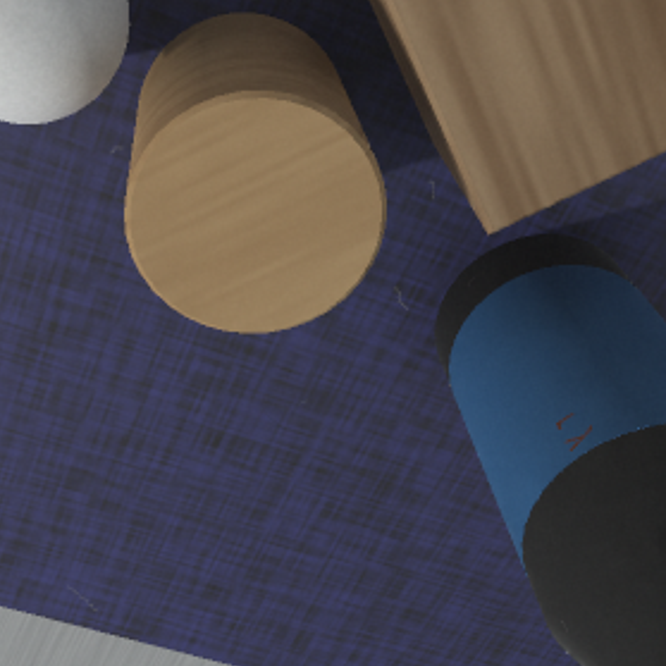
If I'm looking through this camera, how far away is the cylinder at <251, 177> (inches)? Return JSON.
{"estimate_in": 6.1}
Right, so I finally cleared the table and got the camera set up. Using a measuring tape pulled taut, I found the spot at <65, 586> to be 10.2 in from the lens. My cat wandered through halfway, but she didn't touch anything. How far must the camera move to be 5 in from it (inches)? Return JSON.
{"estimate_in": 5.2}
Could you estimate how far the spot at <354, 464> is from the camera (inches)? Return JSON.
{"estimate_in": 9.8}
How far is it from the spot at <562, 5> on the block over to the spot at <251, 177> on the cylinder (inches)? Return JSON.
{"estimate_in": 2}
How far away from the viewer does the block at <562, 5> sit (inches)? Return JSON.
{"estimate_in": 6.1}
